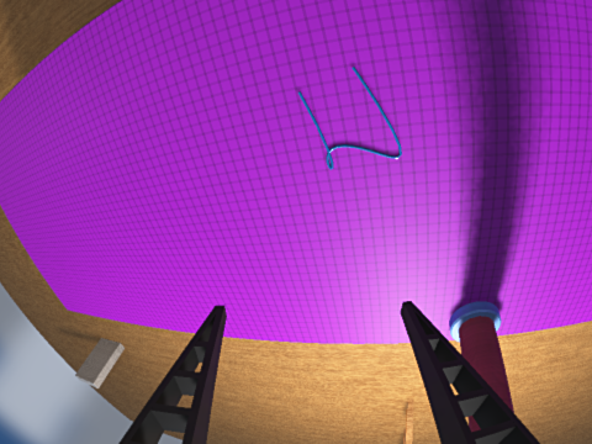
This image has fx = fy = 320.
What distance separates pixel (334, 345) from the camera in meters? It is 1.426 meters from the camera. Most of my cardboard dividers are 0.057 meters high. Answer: 1.426 meters
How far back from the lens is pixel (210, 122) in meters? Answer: about 0.339 meters
